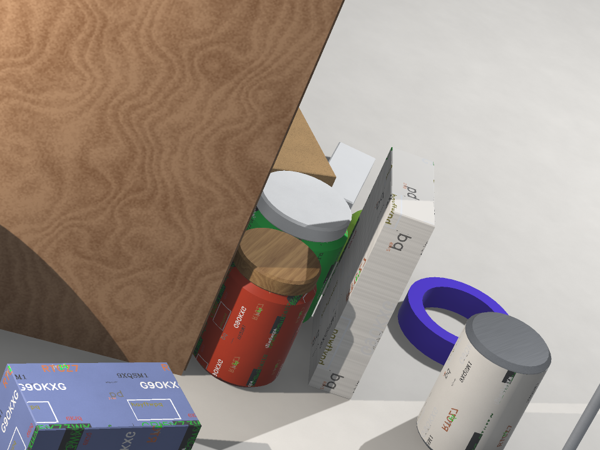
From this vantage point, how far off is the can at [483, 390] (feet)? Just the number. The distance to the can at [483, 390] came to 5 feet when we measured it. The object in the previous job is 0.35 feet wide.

5

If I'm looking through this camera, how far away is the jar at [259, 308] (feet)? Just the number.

4.9

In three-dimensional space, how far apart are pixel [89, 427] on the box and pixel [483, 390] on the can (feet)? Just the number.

1.1

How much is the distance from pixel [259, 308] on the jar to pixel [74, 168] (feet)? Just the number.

0.6

